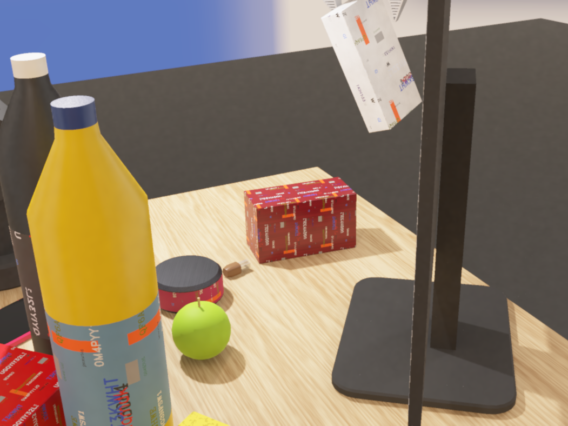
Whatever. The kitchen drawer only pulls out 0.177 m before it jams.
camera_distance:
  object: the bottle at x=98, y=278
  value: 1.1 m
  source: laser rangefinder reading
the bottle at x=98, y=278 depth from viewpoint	1.1 m.
